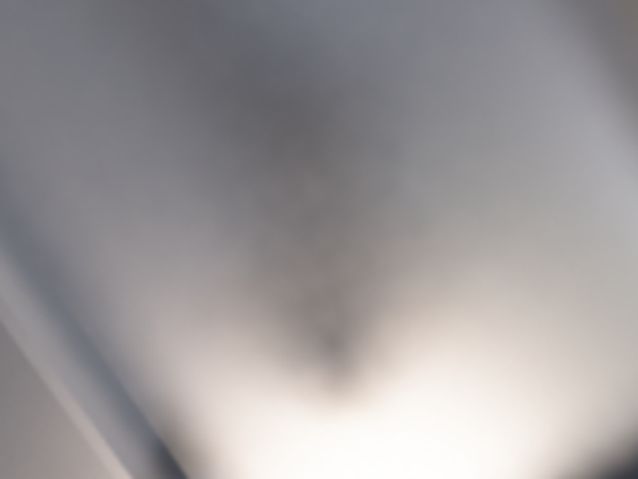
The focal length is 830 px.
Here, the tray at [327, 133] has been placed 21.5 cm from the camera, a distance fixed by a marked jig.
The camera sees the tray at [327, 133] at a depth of 21.5 cm.
